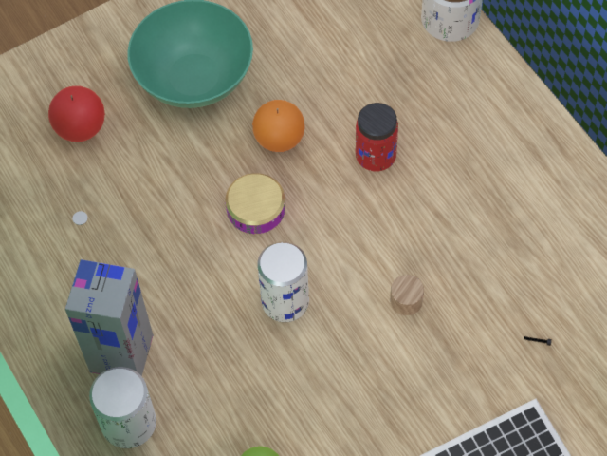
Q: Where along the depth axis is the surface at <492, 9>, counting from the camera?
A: ~2.6 metres
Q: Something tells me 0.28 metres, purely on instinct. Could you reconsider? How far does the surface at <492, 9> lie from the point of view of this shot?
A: ~2.6 metres
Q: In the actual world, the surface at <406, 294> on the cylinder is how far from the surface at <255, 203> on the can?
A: ~0.25 metres
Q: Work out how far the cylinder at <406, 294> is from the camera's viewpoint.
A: ~1.98 metres
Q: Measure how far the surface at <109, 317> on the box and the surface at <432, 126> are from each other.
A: ~0.62 metres
